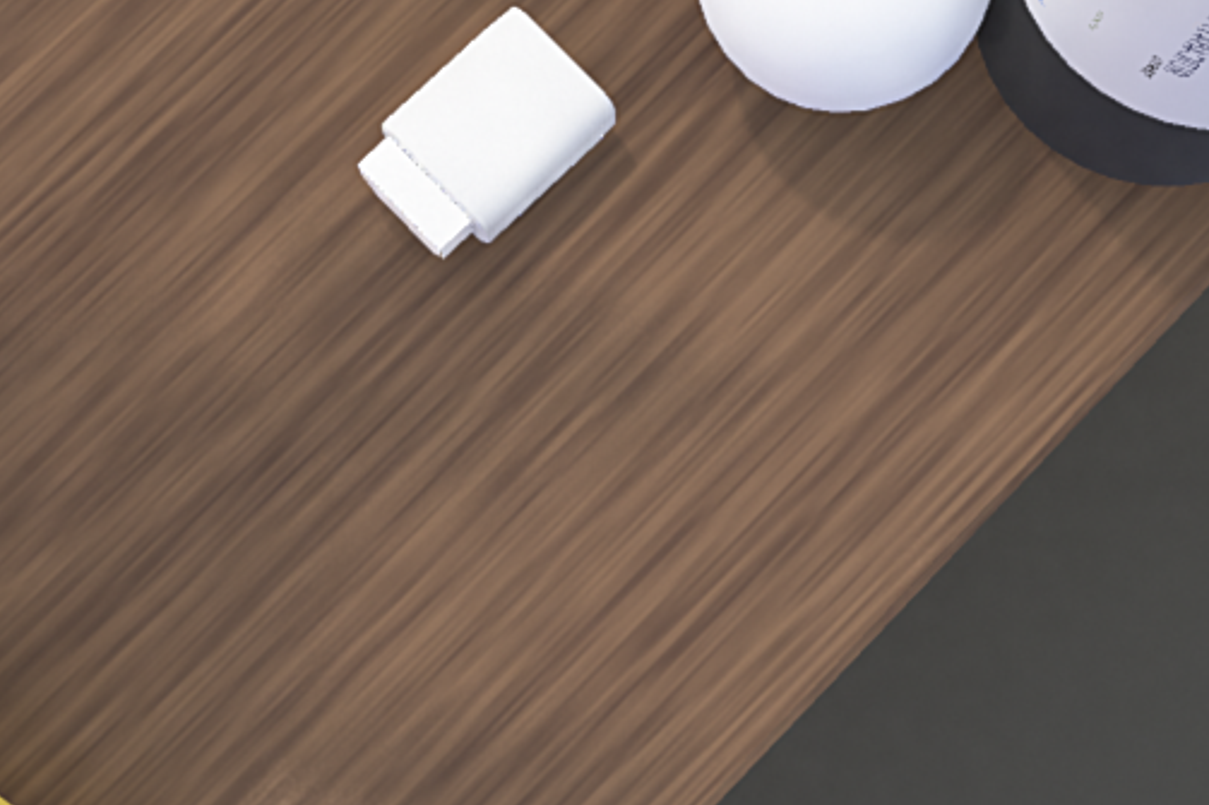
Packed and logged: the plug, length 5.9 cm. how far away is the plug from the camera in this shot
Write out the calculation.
True size ~ 5.9 cm (your figure)
Opposite edges: (400, 216), (567, 60)
Apparent size = sqrt((567 - 400)**2 + (216 - 60)**2) = 229 px
Focal length ~ 2010 px
Depth = focal length * true size / apparent size = 2010 * 5.9 / 229 = 51.8 cm
